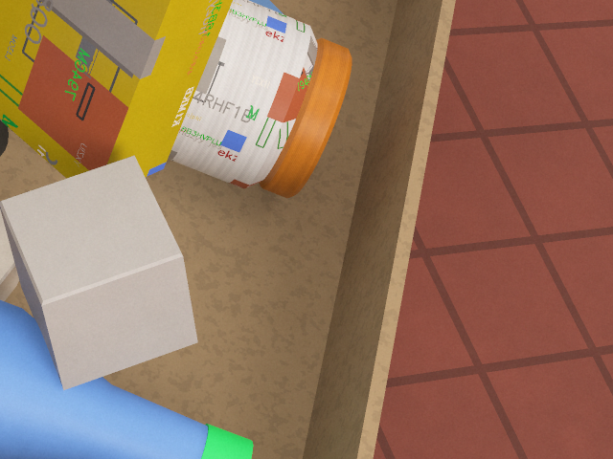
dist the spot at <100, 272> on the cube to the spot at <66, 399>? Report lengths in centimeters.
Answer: 6 centimeters
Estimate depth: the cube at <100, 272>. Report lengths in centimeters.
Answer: 70 centimeters
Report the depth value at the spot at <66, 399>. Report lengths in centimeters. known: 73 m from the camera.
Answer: That 73 m doesn't fit this picture. I'd estimate 73 centimeters.
